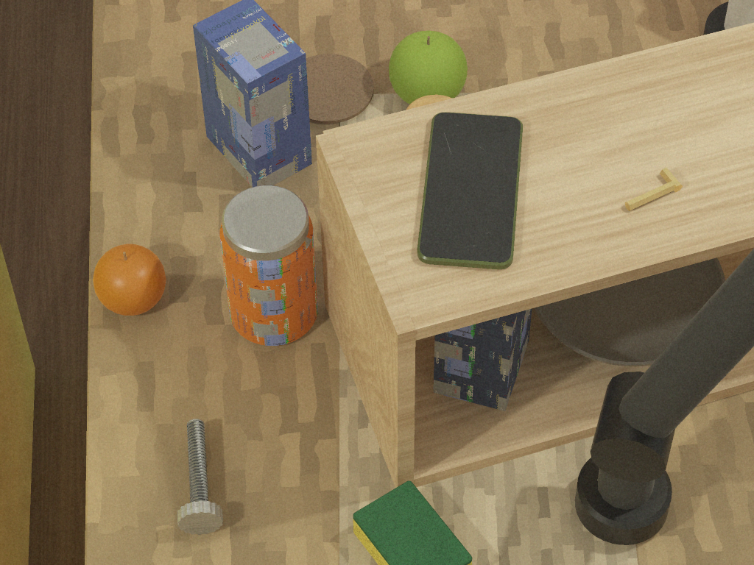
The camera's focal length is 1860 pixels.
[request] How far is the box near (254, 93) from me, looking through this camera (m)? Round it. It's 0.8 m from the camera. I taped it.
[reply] 0.8
